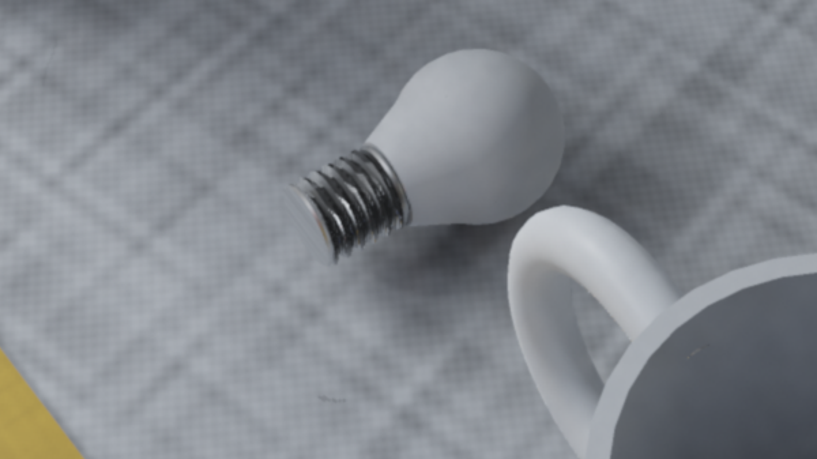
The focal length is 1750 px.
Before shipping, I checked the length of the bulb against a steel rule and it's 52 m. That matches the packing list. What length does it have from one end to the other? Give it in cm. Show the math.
52 m can't be right, so I'll go by the picture.
Distance ≈ 31.2 cm
Endpoints: (326, 266), (542, 79)
Size in pixels = √((542 − 326)² + (266 − 79)²) = 286 px
Actual size = distance × size in pixels / focal length = 31.2 × 286 / 1750 = 5.1 cm
